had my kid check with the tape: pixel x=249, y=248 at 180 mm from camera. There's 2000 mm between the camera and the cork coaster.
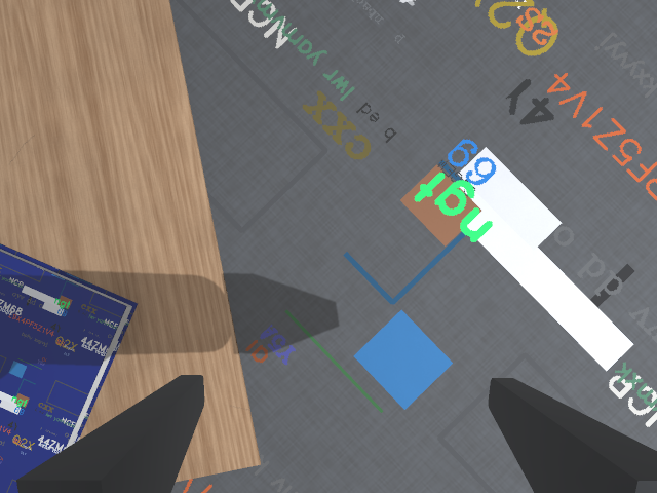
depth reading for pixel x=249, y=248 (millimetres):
180
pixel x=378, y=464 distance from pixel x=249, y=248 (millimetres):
125
